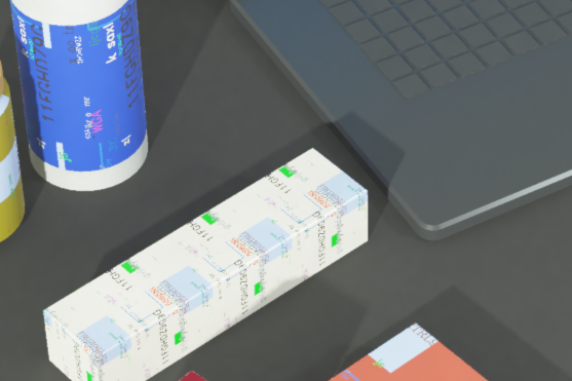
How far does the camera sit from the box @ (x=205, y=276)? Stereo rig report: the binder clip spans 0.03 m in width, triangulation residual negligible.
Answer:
Approx. 1.45 m.
